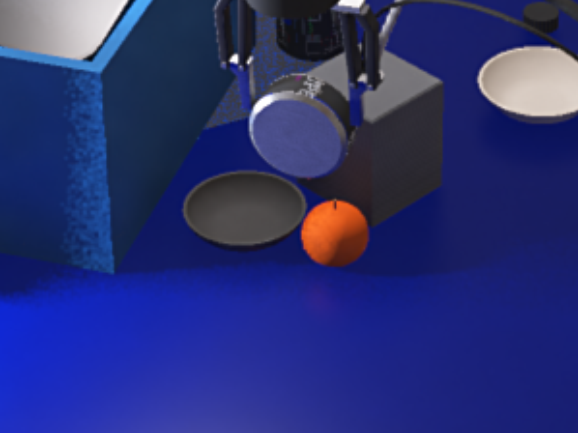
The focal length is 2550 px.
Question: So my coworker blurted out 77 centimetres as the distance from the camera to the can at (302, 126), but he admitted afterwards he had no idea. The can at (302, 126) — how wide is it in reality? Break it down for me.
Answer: Depth: about 207.8 cm
Edge pixels: (259, 99), (347, 152)
Apparent size = sqrt((347 - 259)^2 + (152 - 99)^2) = 103 px
Actual size = depth * apparent size / focal length = 207.8 * 103 / 2550 = 8.4 cm
